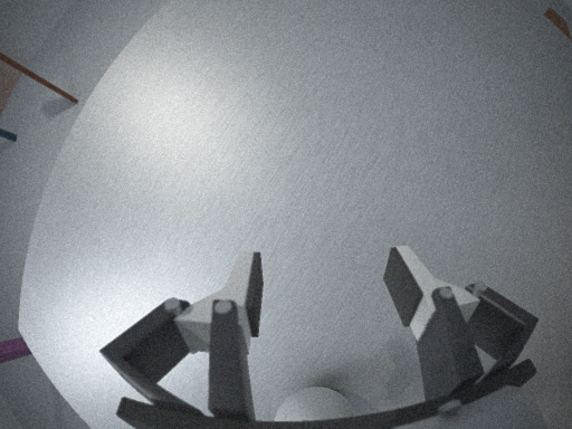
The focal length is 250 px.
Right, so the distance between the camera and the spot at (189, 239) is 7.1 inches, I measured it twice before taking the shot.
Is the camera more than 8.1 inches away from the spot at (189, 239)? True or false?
false
